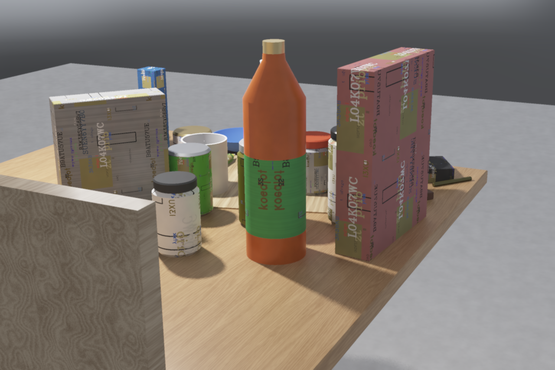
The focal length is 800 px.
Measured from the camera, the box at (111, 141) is 1.23 metres away.
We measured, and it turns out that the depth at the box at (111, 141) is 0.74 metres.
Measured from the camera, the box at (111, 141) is 0.74 metres away.
